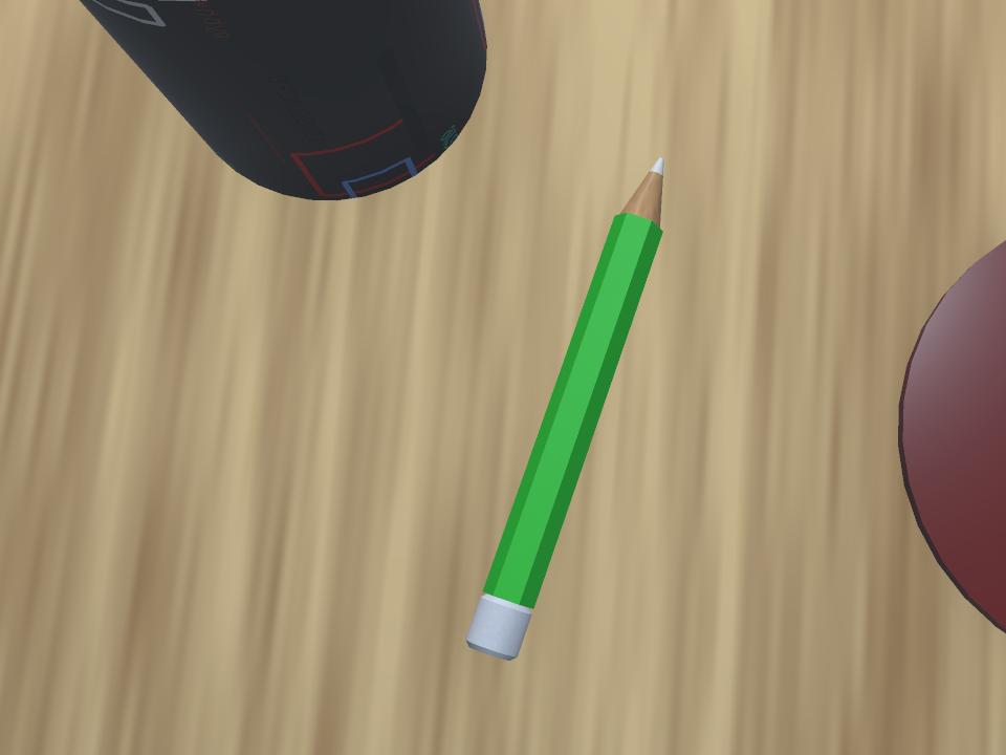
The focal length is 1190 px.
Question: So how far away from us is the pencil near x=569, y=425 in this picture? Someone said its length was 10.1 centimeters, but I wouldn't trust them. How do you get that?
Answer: True span ≈ 9.9 cm
Edge pixels: (489, 655), (659, 158)
Apparent span = √((659 - 489)² + (655 - 158)²) = 525 px
Distance from the camera = focal length × true span / apparent span = 1190 × 9.9 / 525 = 22.4 cm
